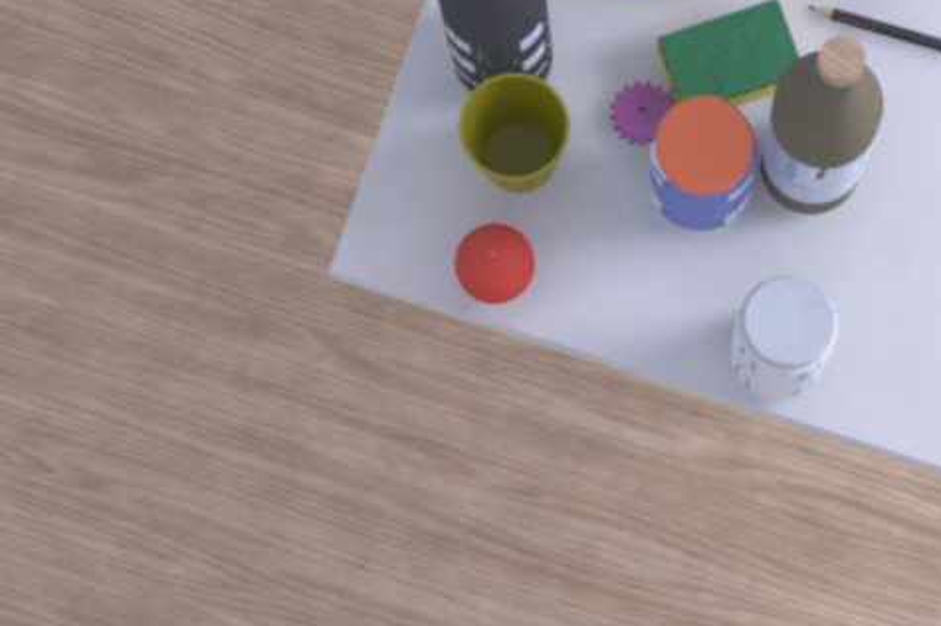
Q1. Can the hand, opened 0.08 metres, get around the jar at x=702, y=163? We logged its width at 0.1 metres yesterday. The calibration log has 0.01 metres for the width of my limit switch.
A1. no

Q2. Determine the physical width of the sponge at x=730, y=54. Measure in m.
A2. 0.09

